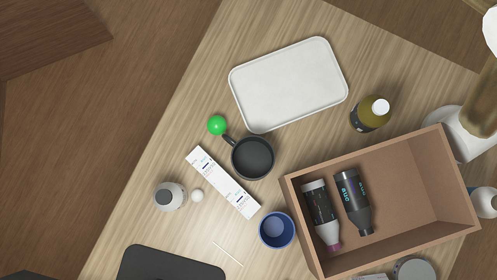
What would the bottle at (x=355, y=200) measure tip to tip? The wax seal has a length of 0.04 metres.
0.14 metres
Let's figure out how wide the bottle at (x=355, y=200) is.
0.05 metres
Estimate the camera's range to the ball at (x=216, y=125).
0.97 metres
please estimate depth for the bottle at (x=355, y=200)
0.94 metres
